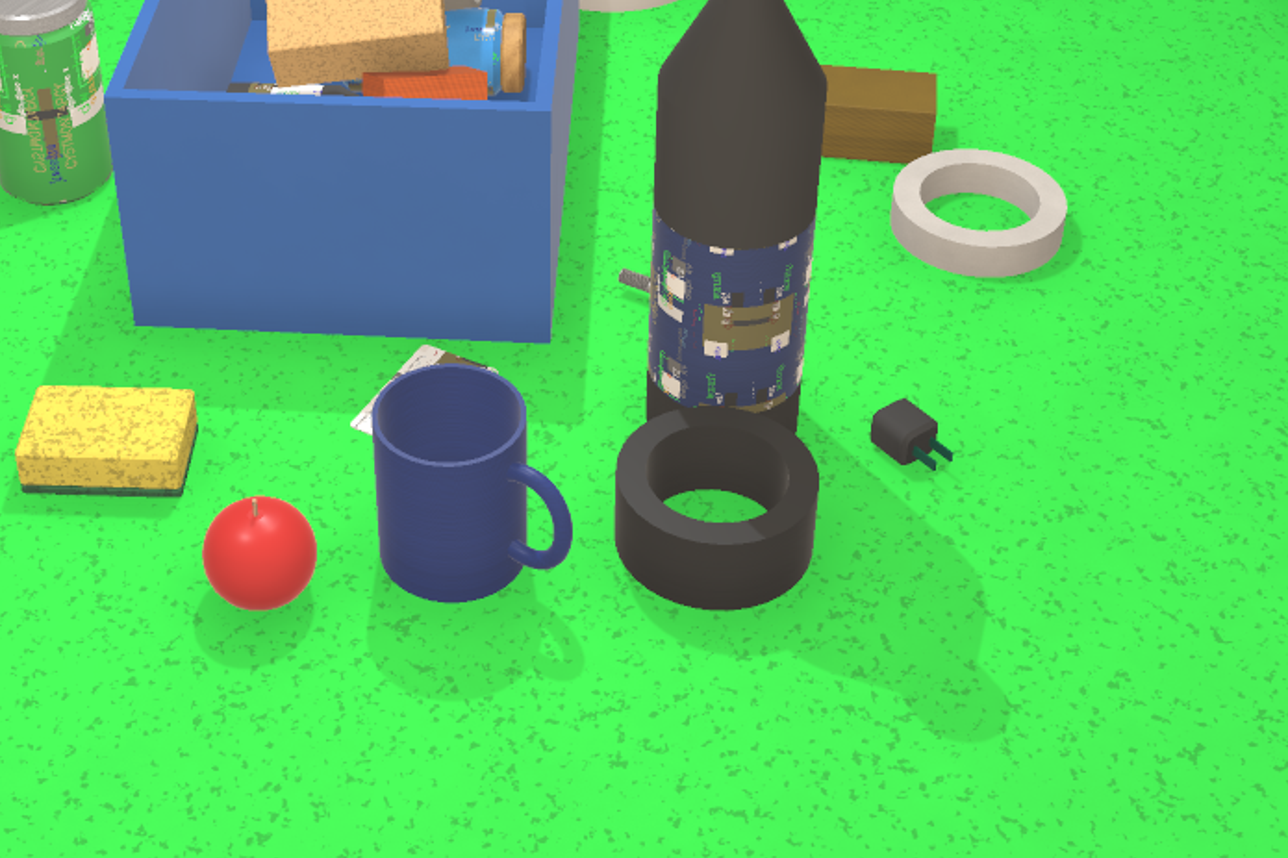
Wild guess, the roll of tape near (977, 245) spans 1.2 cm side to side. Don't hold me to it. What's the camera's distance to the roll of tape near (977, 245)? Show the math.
True span: about 10.8 cm
Endpoints: (891, 202), (1064, 224)
Span in the image = sqrt((1064 - 891)^2 + (224 - 202)^2) = 174 px
Focal length: about 2130 px
Distance from the camera = focal length * true span / span in the image = 2130 * 10.8 / 174 = 132.2 cm
